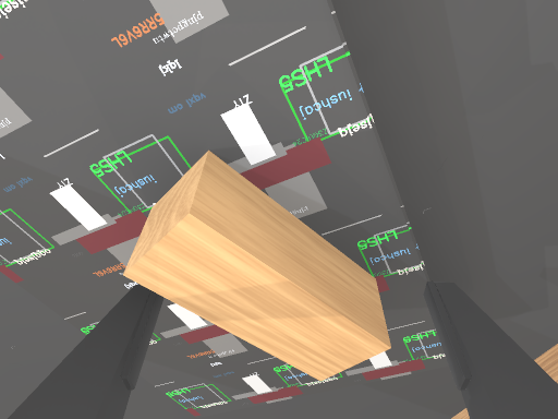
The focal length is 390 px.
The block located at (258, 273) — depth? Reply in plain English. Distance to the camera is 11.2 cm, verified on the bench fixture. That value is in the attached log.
The stated value is 11.2 cm.
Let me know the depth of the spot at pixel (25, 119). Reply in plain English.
It's 11.7 cm away.
